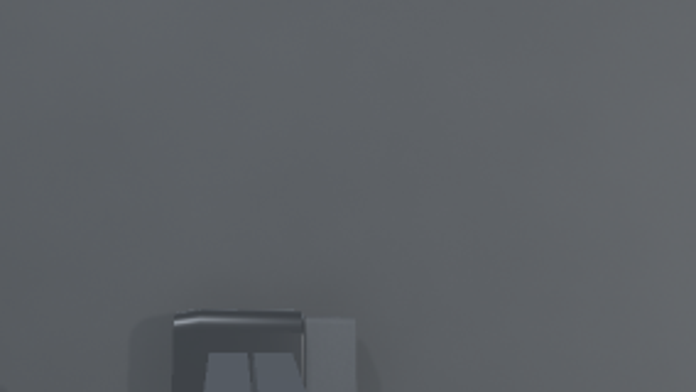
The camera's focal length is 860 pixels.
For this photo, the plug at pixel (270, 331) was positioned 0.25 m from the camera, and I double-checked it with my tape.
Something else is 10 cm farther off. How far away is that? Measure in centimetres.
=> 35 cm
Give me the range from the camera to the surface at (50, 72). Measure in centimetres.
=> About 26.9 cm
